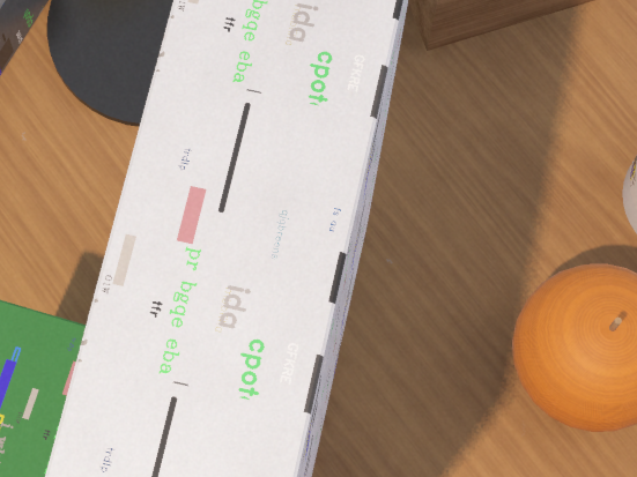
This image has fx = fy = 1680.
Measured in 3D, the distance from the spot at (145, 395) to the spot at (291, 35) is 93 mm.
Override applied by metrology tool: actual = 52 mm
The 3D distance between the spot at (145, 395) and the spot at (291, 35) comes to 52 mm.
